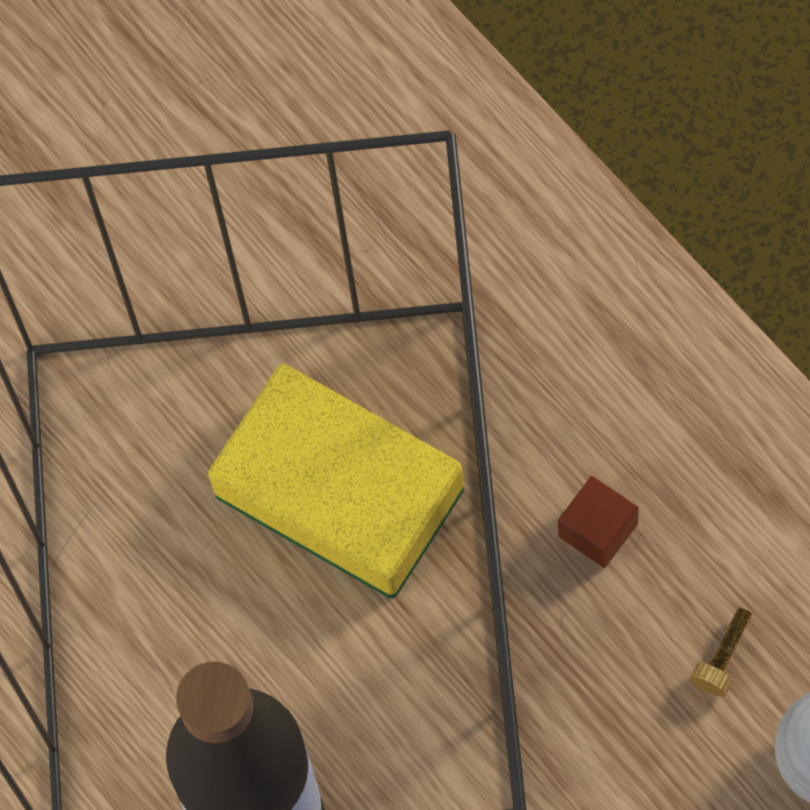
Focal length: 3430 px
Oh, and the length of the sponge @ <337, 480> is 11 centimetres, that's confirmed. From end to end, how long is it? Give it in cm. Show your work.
Real size = 11.0 cm (given)
Answer: 11.0 cm
